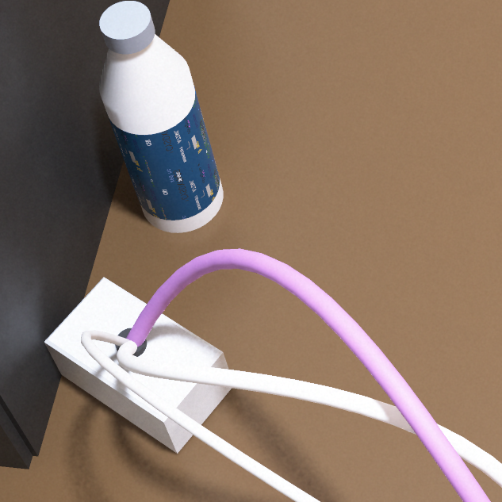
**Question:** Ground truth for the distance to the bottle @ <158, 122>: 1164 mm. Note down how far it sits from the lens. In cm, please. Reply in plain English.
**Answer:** Depth: 116.4 centimeters.

